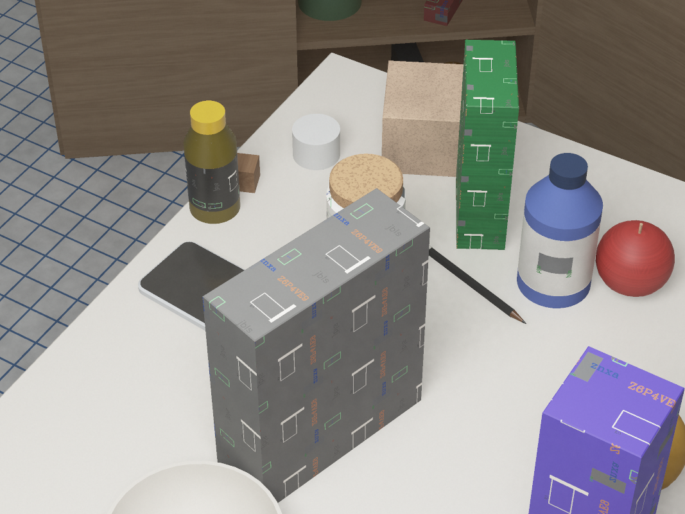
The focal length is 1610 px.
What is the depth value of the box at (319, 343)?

113.9 cm.

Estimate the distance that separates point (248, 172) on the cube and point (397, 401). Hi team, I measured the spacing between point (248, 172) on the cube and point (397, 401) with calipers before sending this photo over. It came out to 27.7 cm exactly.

27.7 cm.

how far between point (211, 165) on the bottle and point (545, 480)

42.8 cm.

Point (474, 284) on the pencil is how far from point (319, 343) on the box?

25.8 cm.

